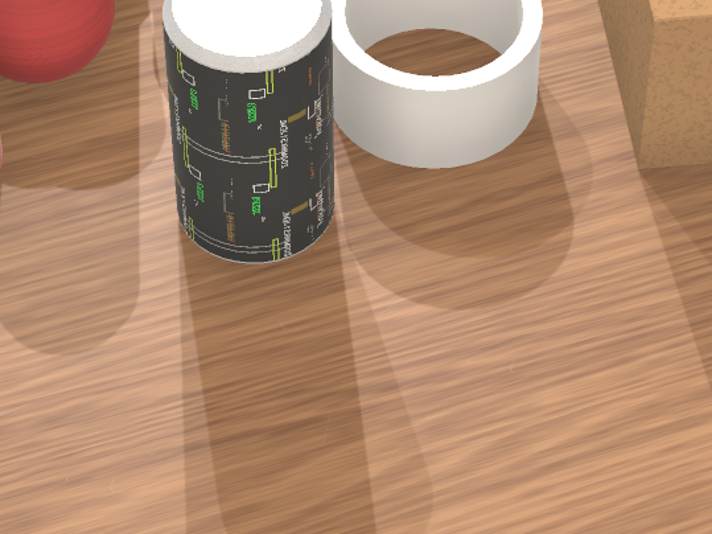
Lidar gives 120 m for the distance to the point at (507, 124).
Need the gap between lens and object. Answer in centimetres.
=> 120 m can't be right. It looks like about 119.1 centimeters.
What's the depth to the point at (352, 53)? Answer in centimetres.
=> I'd estimate 117.1 centimeters.
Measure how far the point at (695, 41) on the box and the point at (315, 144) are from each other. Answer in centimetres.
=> The distance is about 16.1 centimeters.
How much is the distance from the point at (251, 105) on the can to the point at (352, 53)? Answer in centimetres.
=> Around 10.1 centimeters.
